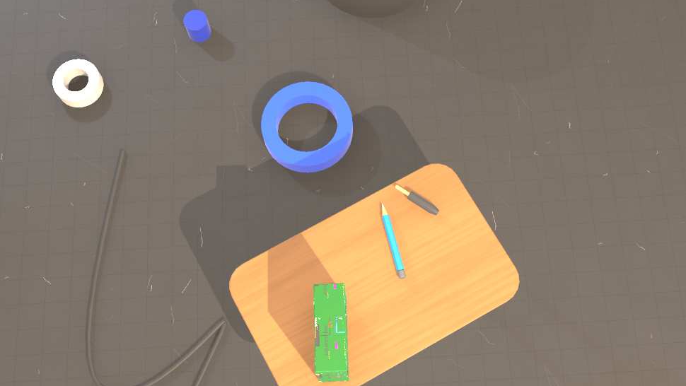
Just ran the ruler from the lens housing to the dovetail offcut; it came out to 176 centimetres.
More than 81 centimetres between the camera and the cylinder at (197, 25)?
yes
